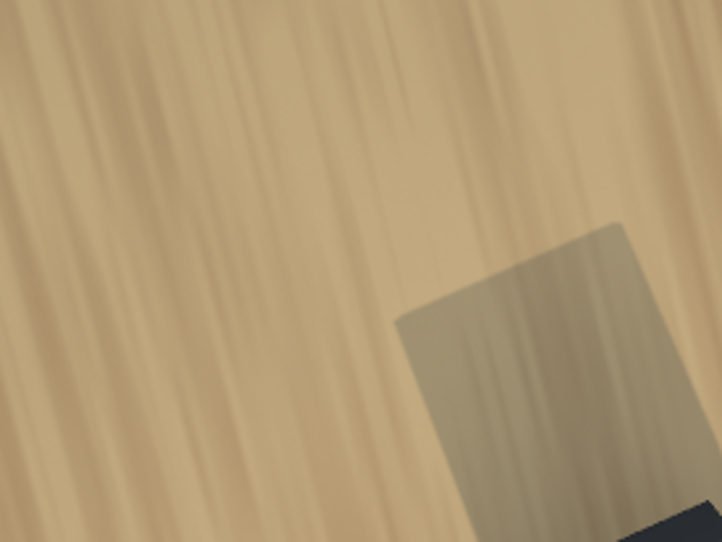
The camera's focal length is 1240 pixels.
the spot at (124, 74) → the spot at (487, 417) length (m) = 0.072
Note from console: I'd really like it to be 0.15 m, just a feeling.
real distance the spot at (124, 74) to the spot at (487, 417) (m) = 0.072
